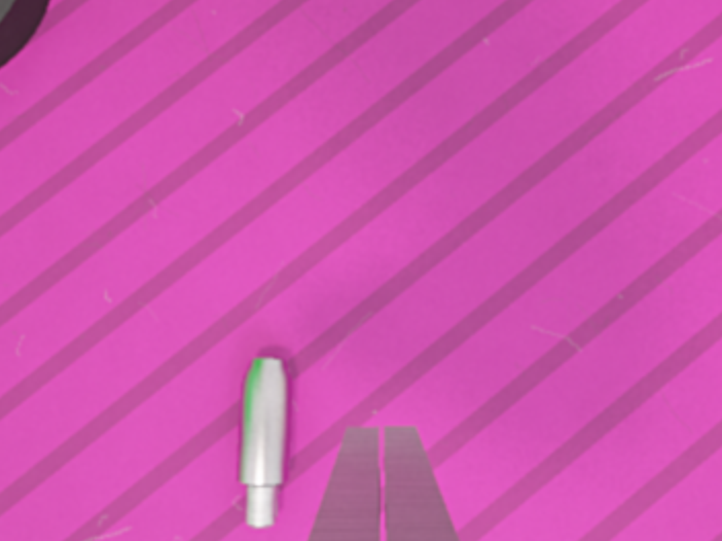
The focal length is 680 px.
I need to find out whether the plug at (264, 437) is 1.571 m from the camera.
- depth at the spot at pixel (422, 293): 0.226 m.
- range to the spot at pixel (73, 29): 0.244 m.
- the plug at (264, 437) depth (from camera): 0.209 m.
